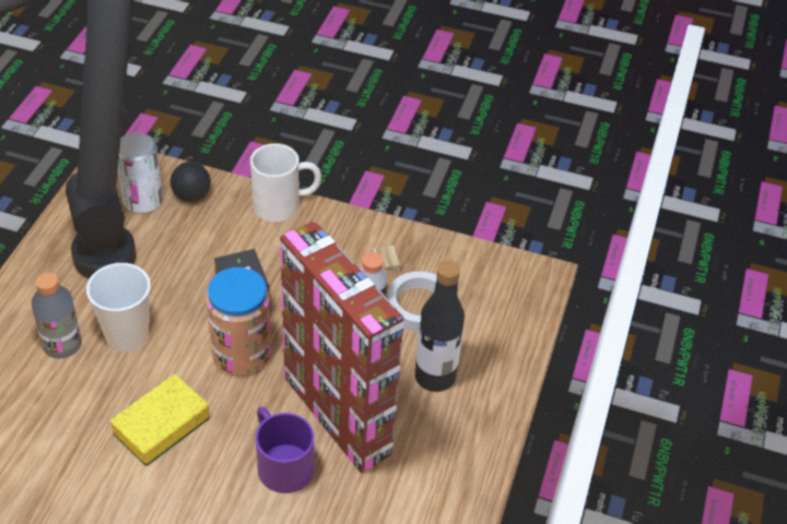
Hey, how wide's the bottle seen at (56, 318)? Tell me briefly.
Looks like 6 cm.

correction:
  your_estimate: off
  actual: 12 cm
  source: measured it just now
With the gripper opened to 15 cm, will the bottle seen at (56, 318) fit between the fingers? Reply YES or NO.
YES

